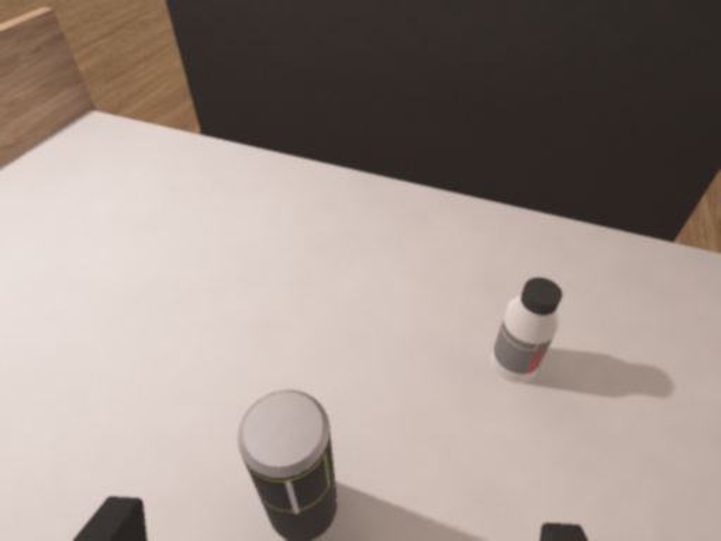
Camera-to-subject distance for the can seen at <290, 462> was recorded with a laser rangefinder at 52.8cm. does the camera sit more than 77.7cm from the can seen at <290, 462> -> No
